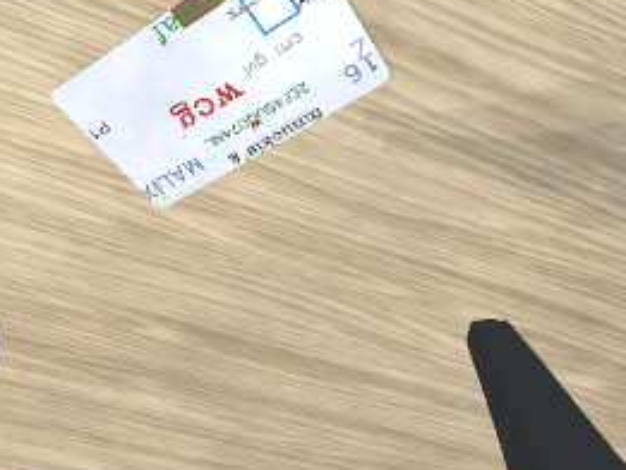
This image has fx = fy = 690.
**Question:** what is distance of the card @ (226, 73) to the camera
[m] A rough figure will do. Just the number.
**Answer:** 0.19

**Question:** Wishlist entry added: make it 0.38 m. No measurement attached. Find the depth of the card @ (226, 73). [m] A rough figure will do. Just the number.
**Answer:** 0.19

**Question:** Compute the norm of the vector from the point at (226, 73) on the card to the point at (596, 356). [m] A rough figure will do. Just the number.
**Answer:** 0.2

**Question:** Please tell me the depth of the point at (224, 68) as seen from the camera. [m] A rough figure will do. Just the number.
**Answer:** 0.19

